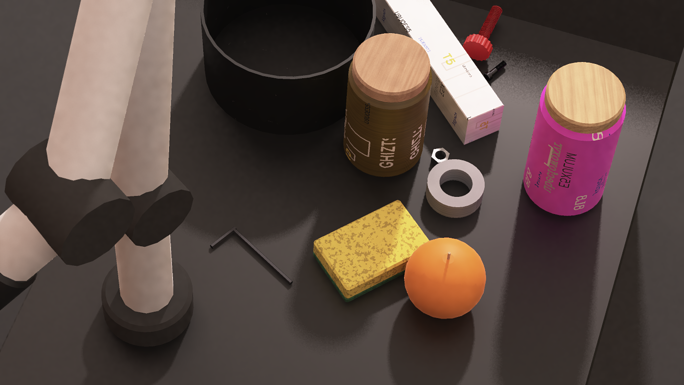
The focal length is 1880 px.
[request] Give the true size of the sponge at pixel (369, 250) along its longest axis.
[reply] 0.1m.
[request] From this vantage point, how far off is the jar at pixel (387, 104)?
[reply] 1.73m.
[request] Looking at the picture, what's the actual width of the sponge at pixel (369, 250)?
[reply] 0.07m.
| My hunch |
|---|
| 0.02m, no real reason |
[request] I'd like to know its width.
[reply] 0.07m.
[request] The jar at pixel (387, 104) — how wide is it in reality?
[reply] 0.08m.
